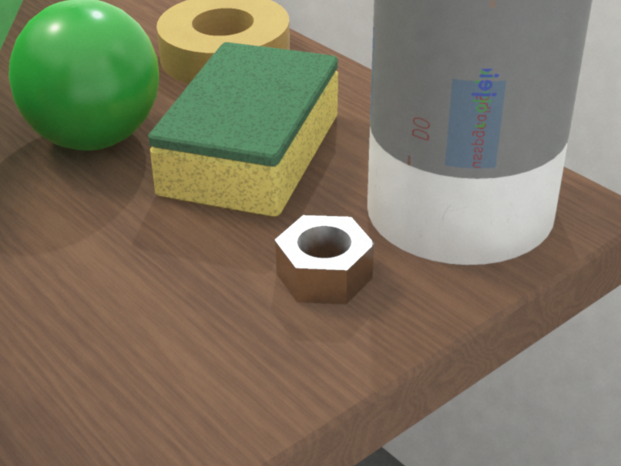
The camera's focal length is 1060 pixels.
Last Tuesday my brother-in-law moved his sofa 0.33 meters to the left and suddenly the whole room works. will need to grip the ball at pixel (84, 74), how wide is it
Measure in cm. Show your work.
Depth ≈ 46.2 cm
Edges: (18, 107), (149, 41)
Apparent size = √((149 - 18)² + (107 - 41)²) = 147 px
Real size = depth · apparent size / focal length = 46.2 · 147 / 1060 = 6.4 cm
